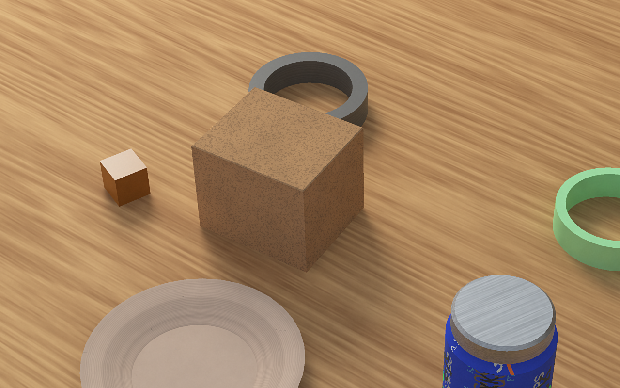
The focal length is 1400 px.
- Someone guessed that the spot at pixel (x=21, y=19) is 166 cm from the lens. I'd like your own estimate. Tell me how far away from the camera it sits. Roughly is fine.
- 132 cm
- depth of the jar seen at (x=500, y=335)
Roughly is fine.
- 80 cm
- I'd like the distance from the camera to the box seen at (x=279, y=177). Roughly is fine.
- 101 cm
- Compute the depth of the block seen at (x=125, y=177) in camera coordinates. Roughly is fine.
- 111 cm
